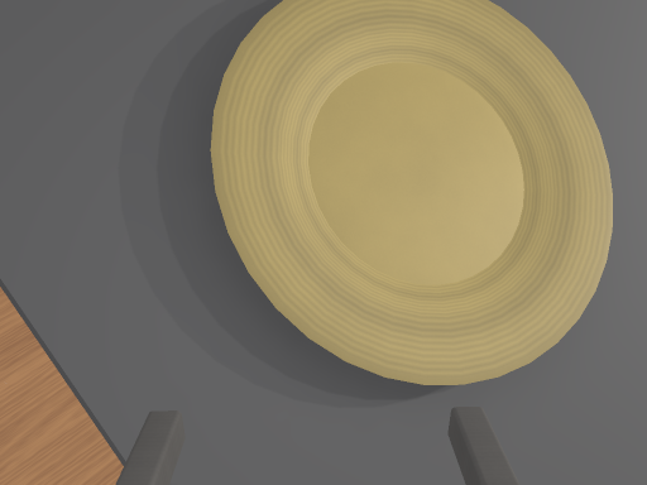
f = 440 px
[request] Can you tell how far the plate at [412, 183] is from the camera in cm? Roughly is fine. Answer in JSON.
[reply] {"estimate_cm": 21}
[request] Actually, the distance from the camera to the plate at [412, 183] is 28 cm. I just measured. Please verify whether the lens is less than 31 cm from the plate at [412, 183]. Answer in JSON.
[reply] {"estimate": true}
